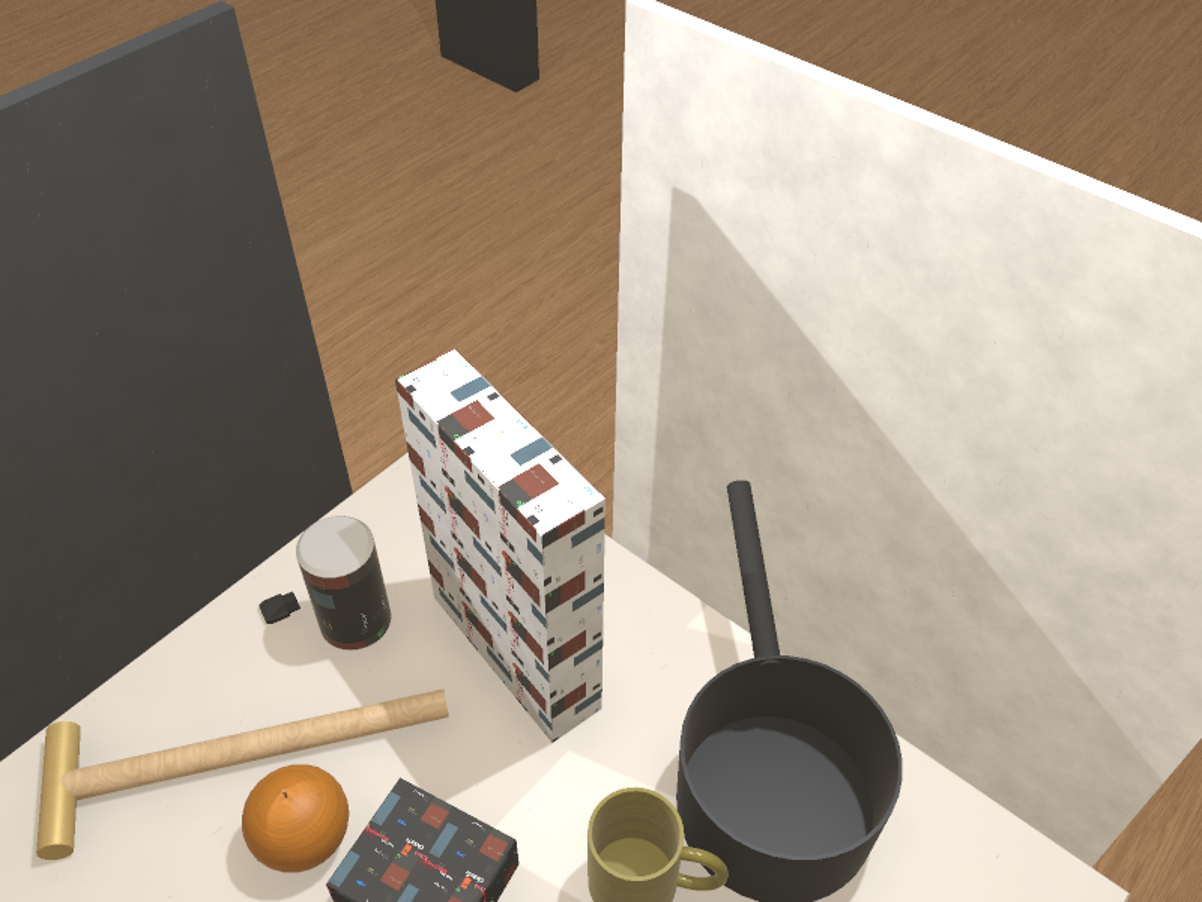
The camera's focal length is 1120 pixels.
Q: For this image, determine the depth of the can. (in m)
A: 0.948 m
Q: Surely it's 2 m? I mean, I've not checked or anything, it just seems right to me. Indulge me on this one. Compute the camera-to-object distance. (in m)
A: 0.948 m
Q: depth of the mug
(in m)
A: 0.903 m
